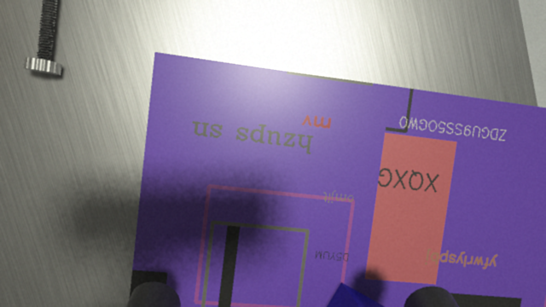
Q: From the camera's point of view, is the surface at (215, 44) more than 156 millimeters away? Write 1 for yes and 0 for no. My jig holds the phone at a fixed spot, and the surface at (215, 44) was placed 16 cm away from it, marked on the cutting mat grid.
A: 1
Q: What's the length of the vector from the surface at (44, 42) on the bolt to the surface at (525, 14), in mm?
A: Straight line: 205 millimeters.
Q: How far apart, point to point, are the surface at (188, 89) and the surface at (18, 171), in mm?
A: Straight line: 81 millimeters.
